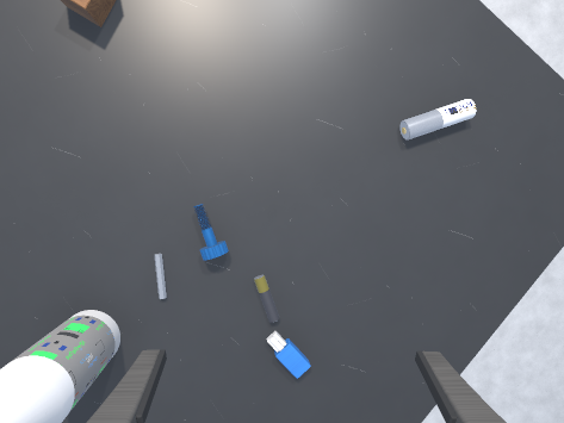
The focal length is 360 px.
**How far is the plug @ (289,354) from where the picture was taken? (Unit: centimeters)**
33.2

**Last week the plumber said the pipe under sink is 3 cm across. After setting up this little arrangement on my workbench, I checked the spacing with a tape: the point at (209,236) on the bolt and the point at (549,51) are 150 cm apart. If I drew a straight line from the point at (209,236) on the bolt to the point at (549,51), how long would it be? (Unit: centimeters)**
150

